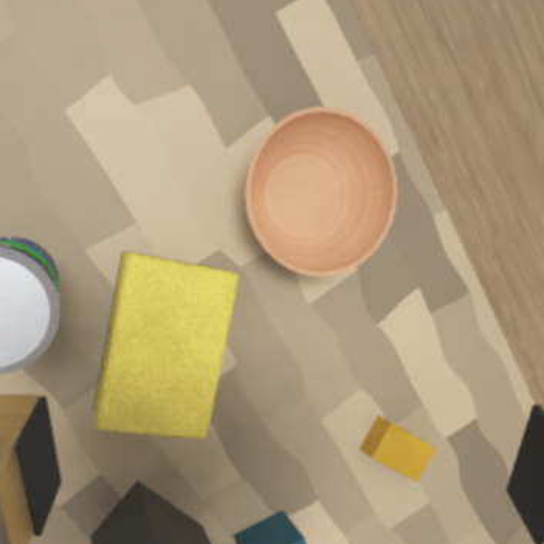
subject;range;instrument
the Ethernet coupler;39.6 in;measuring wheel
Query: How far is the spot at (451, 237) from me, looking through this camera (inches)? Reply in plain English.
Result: That's 17.9 in.
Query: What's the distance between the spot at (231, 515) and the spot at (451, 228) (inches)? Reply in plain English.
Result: Around 10.9 in.
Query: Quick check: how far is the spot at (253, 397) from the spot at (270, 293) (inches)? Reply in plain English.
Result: The distance is about 3 in.
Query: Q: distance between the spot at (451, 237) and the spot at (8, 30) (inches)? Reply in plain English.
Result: ~13.3 in
